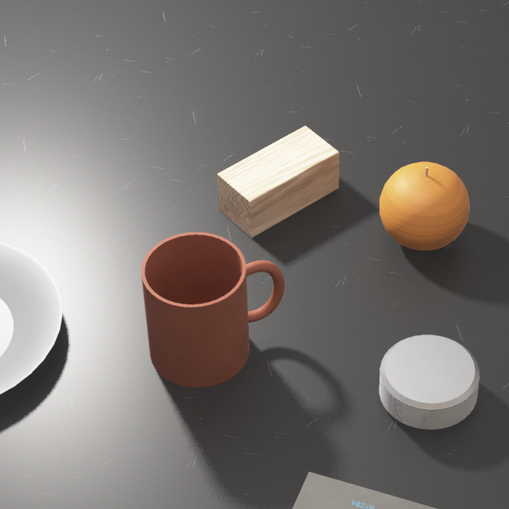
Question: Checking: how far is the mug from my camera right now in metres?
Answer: 1.39

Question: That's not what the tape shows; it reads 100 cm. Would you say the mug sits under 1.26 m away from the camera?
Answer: Yes

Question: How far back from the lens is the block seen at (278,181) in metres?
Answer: 1.12

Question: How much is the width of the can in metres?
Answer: 0.06

